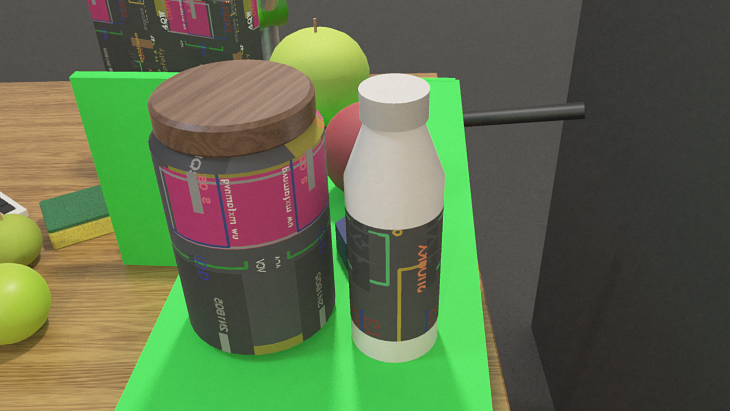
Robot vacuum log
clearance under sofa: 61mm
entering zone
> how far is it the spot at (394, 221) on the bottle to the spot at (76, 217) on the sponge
650mm
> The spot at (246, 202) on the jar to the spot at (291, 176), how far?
22mm
